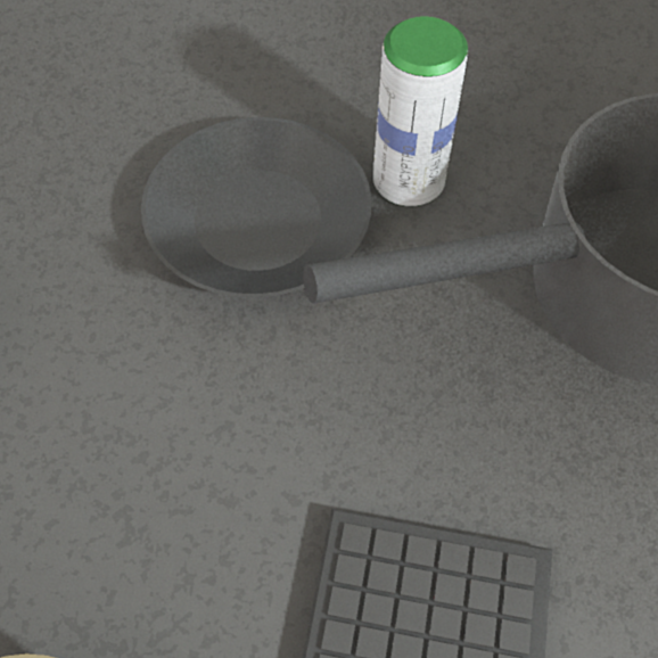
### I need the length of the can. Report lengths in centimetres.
13.5

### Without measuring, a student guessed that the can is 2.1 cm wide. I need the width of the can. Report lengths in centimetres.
5.1

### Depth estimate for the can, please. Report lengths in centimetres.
61.8

